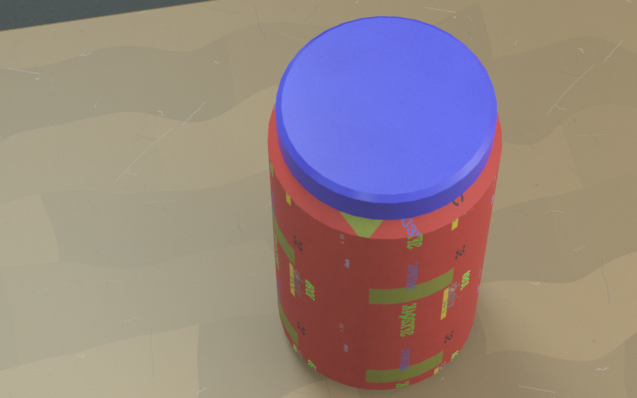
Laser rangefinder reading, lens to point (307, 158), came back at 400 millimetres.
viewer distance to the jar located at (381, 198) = 396 millimetres
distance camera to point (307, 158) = 400 millimetres
